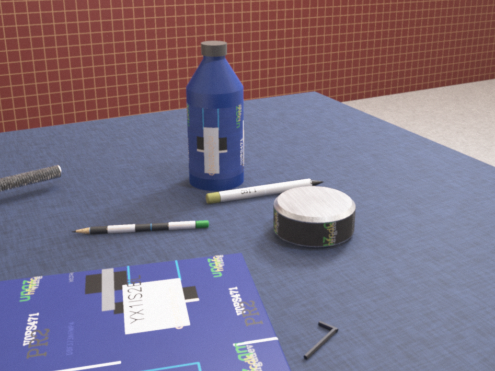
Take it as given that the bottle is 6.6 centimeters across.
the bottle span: 17.9 centimeters.
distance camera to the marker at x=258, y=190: 75 centimeters.
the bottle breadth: 6.6 centimeters.
